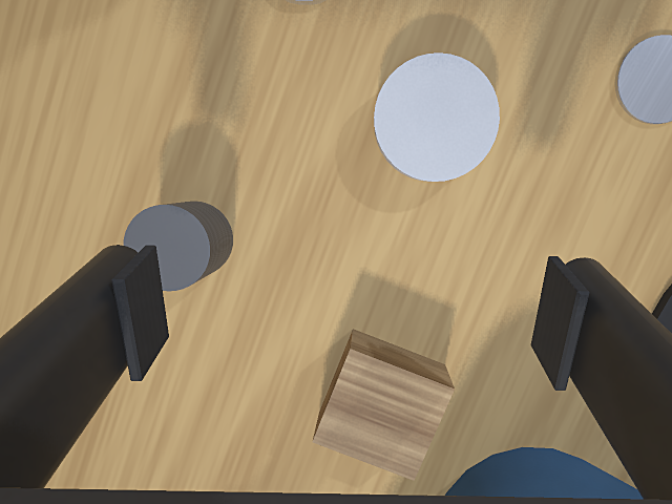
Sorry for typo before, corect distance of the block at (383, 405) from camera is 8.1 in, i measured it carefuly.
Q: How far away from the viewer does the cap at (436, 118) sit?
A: ~7.7 in
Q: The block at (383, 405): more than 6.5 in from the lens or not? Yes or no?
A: Yes
